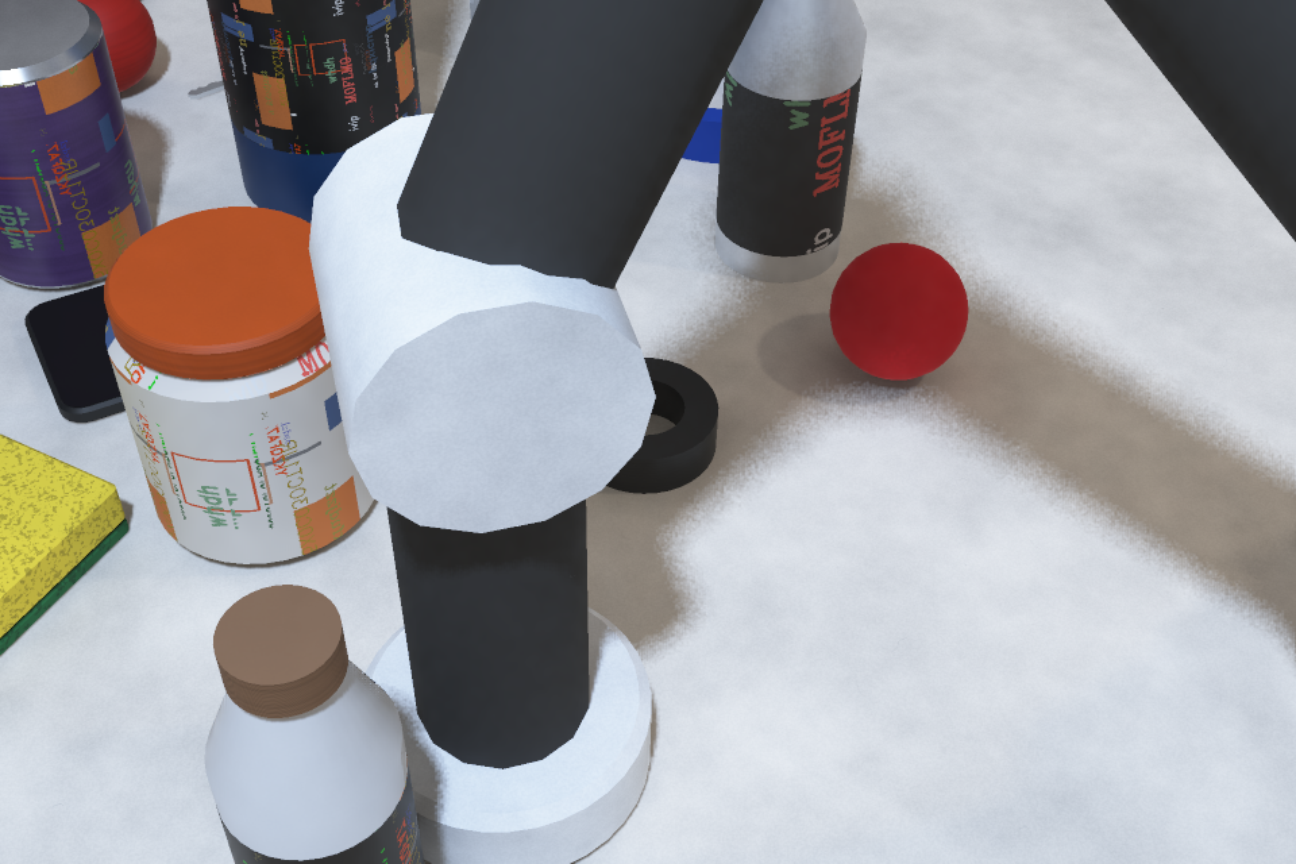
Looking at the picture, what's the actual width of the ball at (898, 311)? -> approximately 54 mm
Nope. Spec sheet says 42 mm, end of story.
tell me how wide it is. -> 42 mm
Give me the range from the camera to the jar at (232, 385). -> approximately 395 mm
